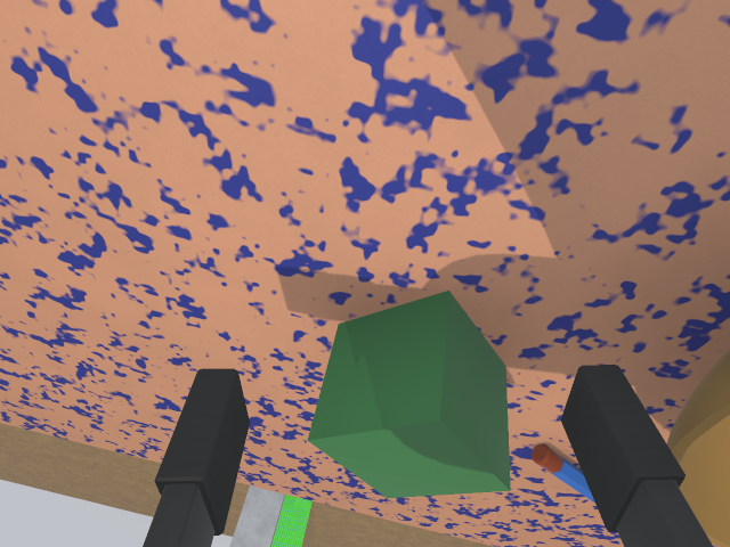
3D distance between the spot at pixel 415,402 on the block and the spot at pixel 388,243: 4.6 cm
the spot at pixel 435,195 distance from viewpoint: 12.5 cm
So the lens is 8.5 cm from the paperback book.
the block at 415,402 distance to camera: 12.8 cm
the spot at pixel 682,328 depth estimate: 14.4 cm
